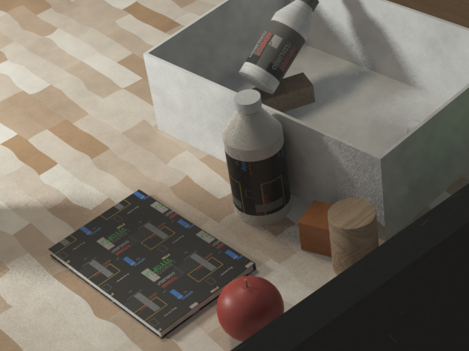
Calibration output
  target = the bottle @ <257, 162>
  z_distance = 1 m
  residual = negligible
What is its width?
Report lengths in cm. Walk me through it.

Distance from the camera ≈ 100.0 cm (your figure)
Edges: (226, 161), (285, 152)
Apparent size = sqrt((285 - 226)^2 + (161 - 152)^2) = 60 px
Focal length ≈ 1250 px
Real size = distance from the camera * apparent size / focal length = 100.0 * 60 / 1250 = 4.8 cm
